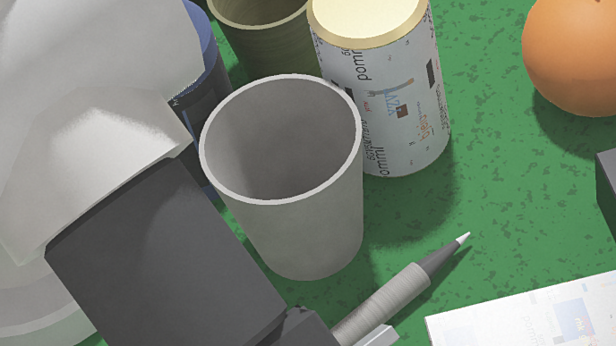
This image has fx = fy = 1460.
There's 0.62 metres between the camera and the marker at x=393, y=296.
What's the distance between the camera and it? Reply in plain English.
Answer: The stated value is 0.62 metres.
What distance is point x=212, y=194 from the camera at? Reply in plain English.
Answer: It's 0.68 metres away.
